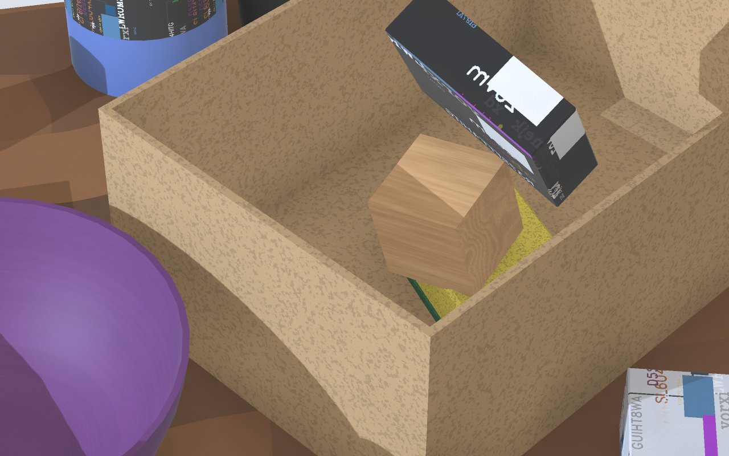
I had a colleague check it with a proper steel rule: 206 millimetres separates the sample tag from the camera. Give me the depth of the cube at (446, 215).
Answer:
839 millimetres.
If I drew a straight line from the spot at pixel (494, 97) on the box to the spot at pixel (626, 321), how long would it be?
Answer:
134 millimetres.
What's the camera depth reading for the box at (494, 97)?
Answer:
785 millimetres.
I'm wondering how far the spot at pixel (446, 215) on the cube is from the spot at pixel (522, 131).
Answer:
75 millimetres.
